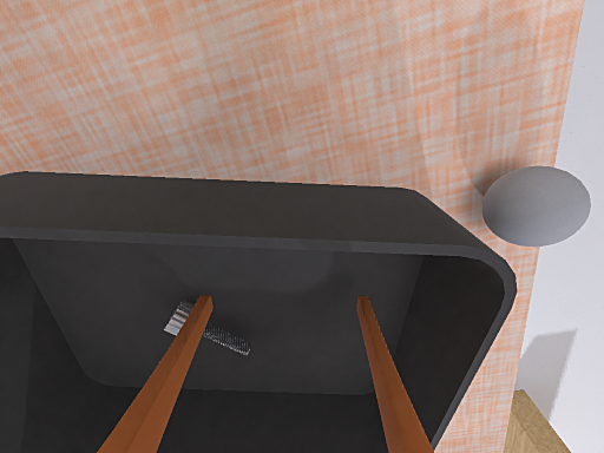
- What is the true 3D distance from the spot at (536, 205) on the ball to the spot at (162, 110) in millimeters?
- I get 160 millimetres.
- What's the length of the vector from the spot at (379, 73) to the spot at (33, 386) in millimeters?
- Straight line: 257 millimetres.
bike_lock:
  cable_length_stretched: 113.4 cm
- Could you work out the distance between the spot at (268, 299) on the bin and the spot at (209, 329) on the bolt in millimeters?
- Approximately 40 millimetres.
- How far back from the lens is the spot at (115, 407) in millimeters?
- I'd say 184 millimetres.
